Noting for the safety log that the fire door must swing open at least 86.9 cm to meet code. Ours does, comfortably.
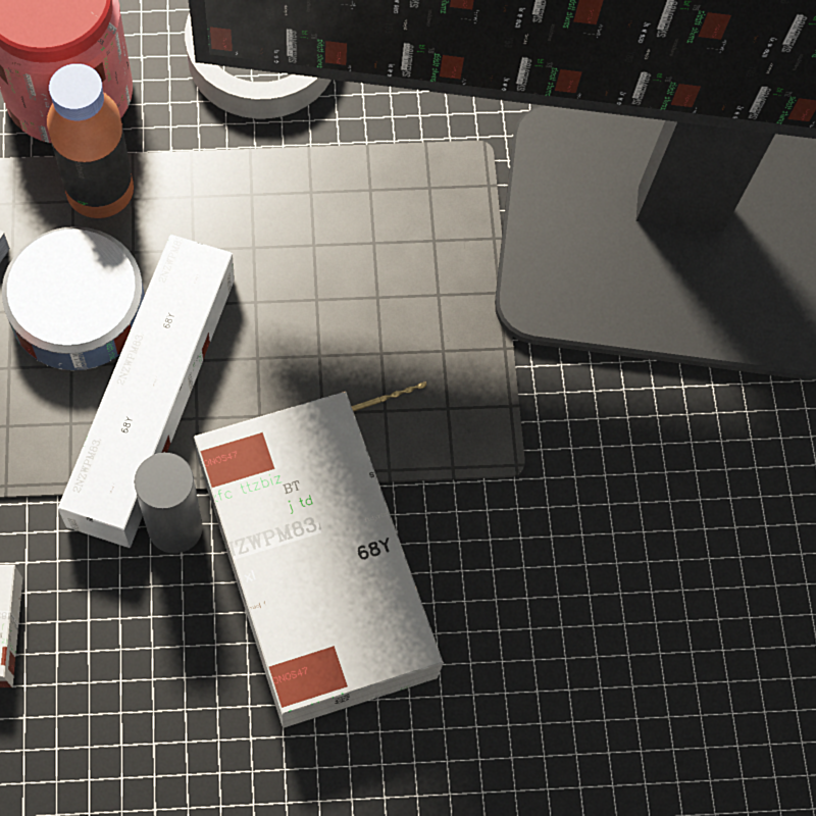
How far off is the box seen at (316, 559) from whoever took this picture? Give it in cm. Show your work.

Real span ≈ 17.2 cm
Edge pixels: (273, 413), (364, 701)
Span in pixels = √((364 − 273)² + (701 − 413)²) = 302 px
Focal length ≈ 1570 px
Depth = focal length × real span / span in pixels = 1570 × 17.2 / 302 = 89.4 cm
